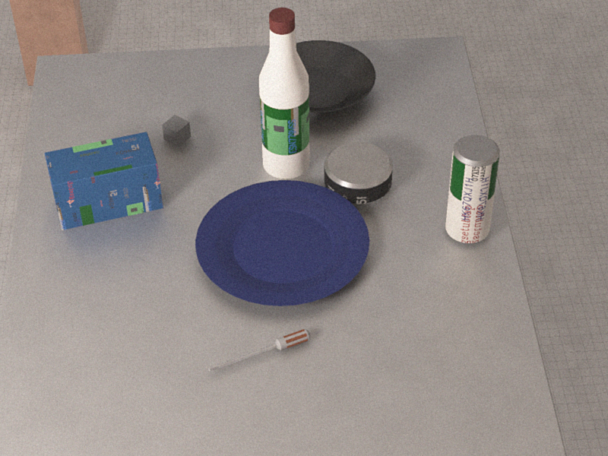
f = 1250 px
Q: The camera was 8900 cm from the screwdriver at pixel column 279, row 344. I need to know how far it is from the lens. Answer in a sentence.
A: About 138 cm, going by the photo. Is 8900 cm a typo?
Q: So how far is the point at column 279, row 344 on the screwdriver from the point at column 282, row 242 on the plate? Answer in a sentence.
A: I'd say 16 cm.
